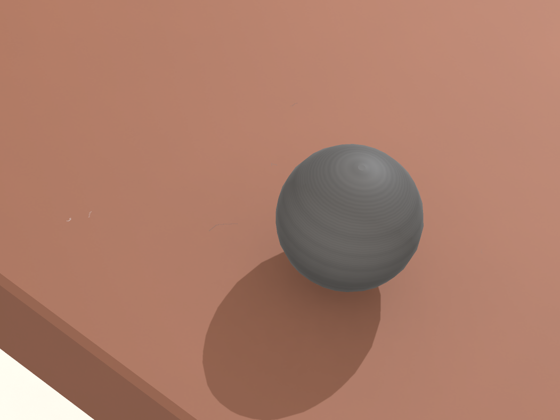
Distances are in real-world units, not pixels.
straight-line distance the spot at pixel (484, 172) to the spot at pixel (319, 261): 87 millimeters
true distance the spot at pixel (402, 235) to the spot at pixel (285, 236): 34 millimeters
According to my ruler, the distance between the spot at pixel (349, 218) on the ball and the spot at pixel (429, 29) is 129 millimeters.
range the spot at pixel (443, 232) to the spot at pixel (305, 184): 63 millimeters
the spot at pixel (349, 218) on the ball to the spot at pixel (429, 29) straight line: 129 millimeters
